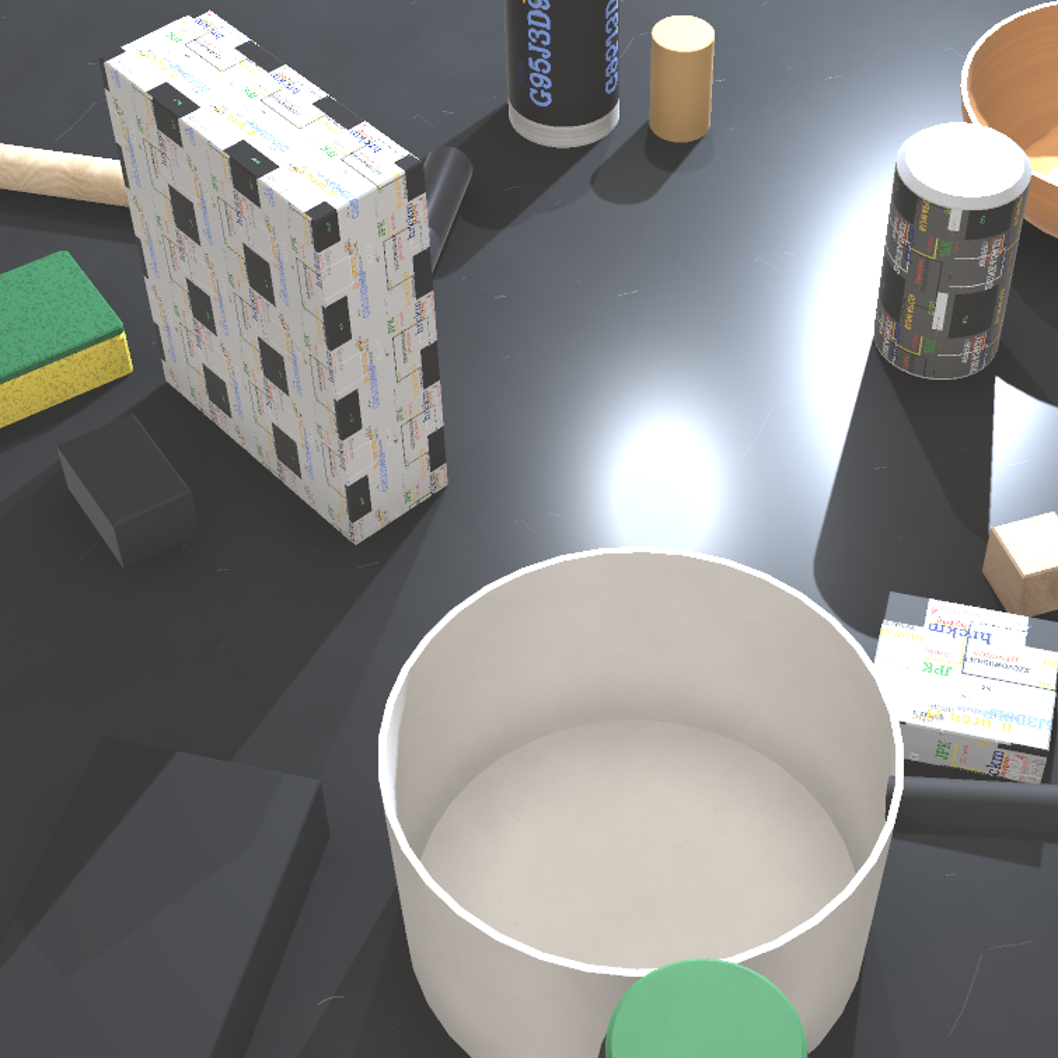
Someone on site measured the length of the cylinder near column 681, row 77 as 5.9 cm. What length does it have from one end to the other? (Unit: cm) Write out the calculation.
Actual size ≈ 5.9 cm (as stated)
No estimate is needed, so the answer is 5.9 cm.
